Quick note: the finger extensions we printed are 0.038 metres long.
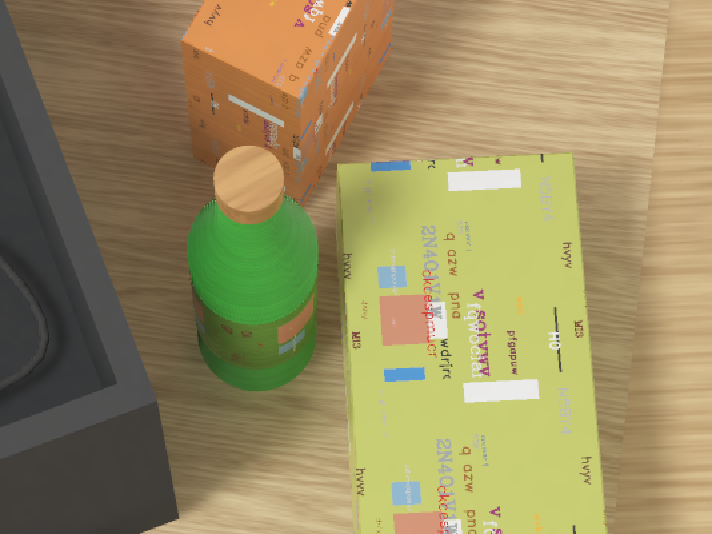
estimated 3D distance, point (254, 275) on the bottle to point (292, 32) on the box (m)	0.12
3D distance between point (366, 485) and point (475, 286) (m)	0.11
